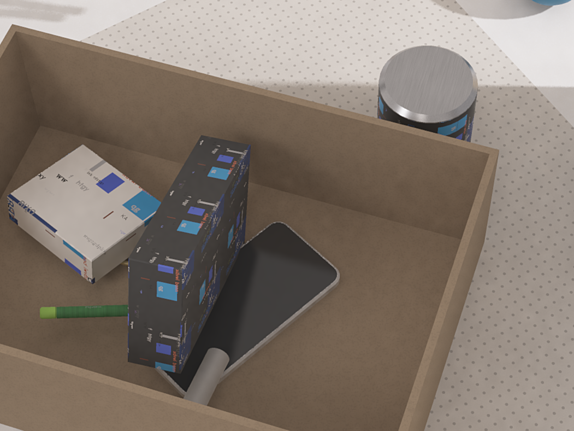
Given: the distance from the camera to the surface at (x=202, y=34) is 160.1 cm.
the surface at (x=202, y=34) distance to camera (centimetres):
160.1
